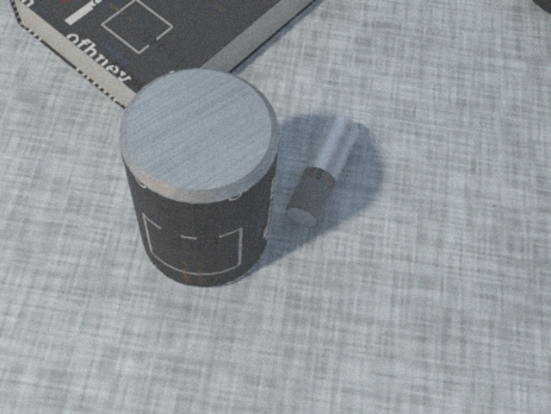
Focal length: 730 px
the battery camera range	43.3 cm.
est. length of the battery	7.2 cm.
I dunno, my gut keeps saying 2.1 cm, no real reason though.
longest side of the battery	7.2 cm.
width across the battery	2 cm.
